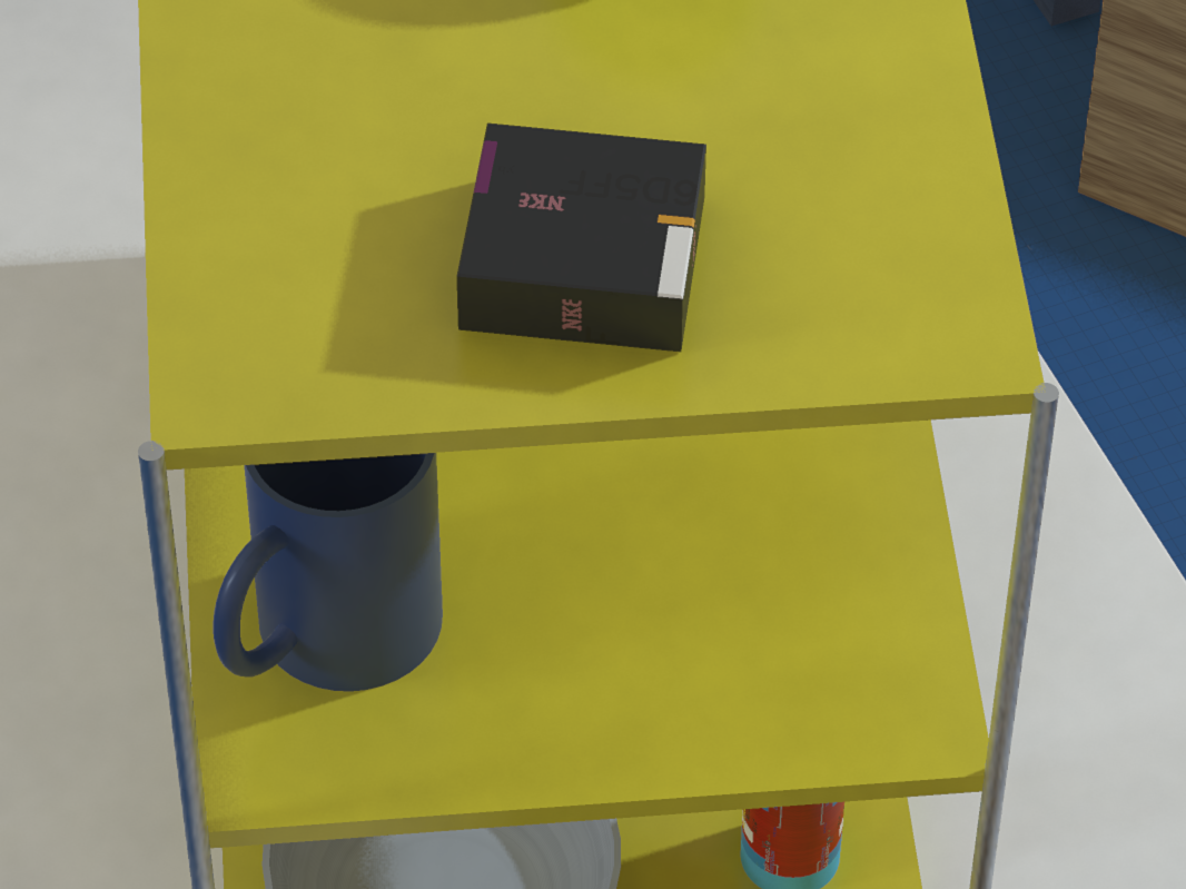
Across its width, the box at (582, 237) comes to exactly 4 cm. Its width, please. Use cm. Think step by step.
Real size ≈ 4.0 cm (given)
So the width is 4.0 cm.
